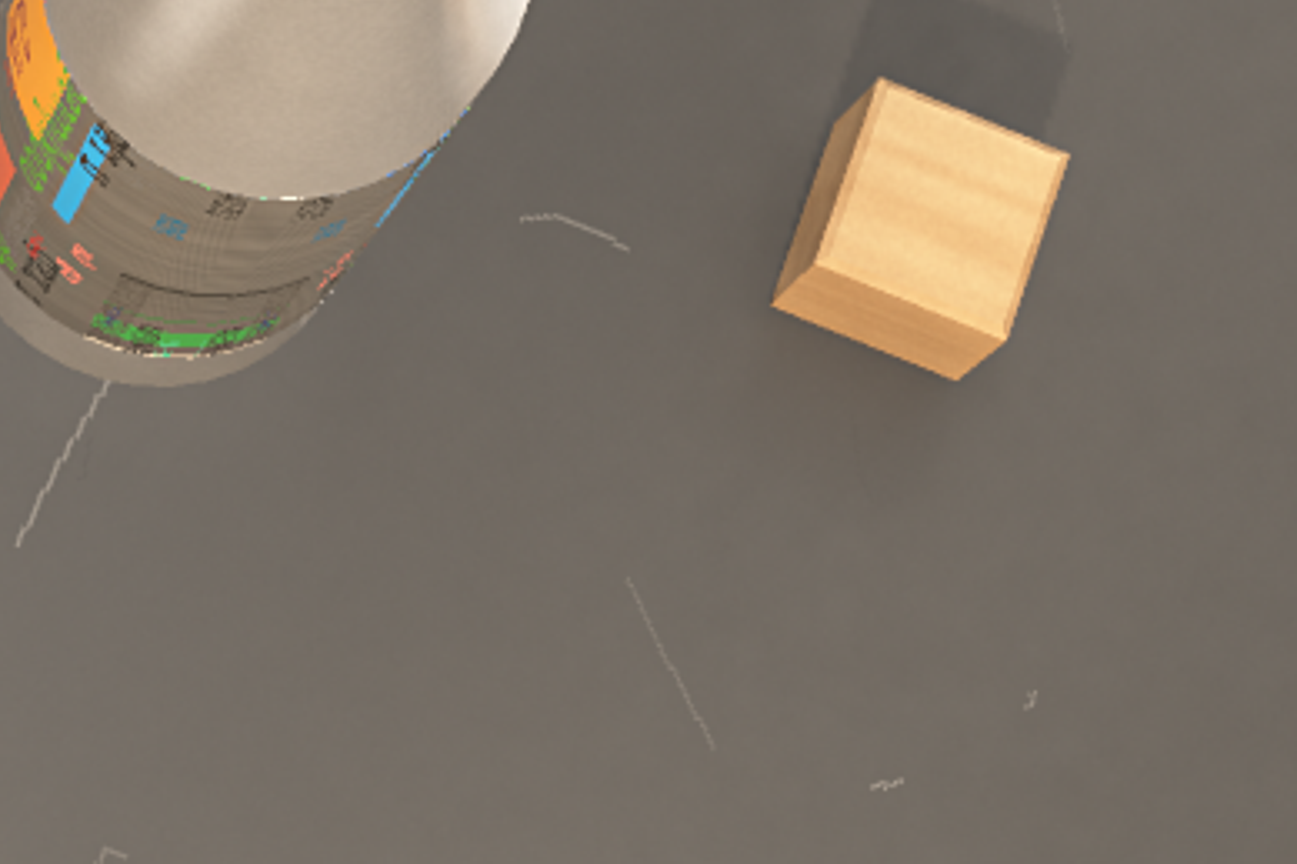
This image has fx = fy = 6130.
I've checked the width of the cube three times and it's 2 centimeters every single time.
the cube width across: 2 centimeters.
